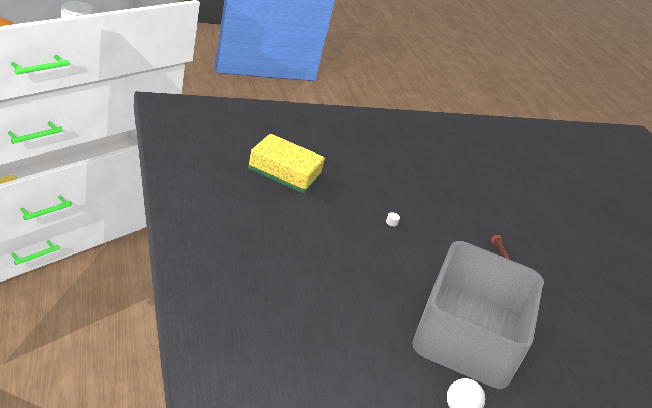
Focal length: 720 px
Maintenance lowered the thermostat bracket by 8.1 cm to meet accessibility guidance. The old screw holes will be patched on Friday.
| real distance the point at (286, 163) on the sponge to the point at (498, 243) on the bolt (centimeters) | 32 |
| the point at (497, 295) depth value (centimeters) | 91 |
